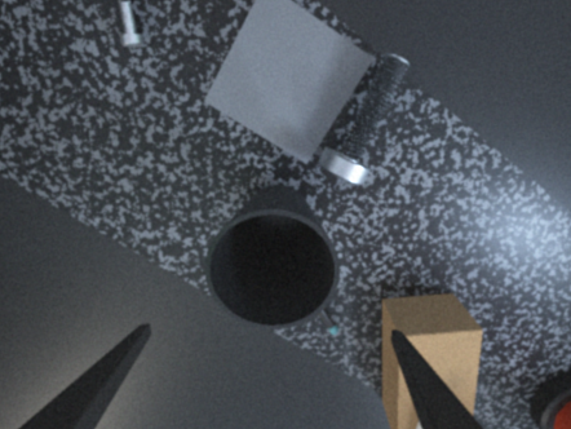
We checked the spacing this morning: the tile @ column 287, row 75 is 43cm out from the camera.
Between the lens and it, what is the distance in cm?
The camera is separated from the tile @ column 287, row 75 by 43cm.
